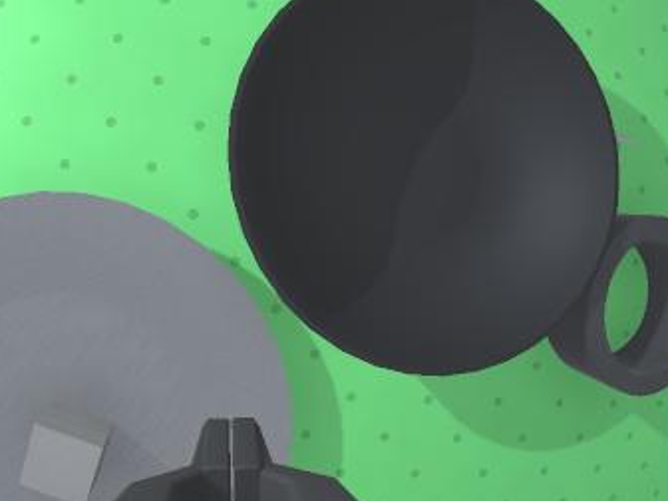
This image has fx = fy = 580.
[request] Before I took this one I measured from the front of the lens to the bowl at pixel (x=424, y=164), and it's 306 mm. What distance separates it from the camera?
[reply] 306 mm.
